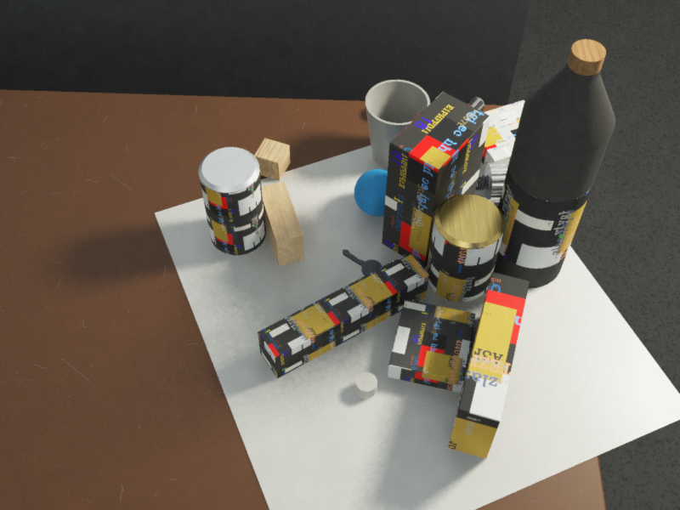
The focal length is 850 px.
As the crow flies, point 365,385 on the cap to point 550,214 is 25.8 centimeters.
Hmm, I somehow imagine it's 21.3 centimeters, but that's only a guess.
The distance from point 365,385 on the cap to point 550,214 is 25.8 centimeters.
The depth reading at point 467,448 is 84.4 centimeters.
